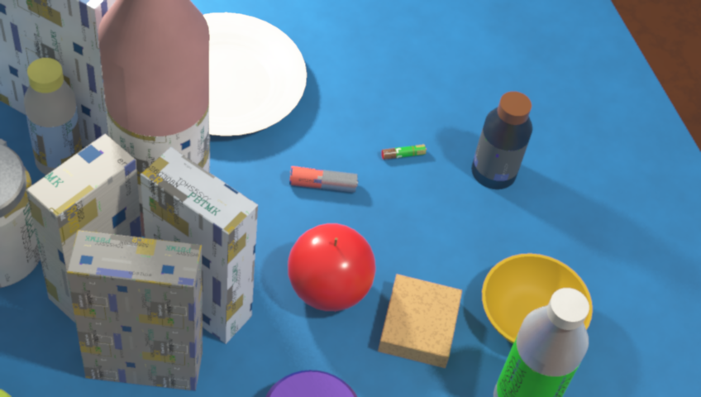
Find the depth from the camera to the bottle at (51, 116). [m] 1.076 m
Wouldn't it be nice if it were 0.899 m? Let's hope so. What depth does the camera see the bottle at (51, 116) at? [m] 1.076 m
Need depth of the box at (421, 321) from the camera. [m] 1.069 m
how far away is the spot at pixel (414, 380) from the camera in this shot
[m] 1.059 m
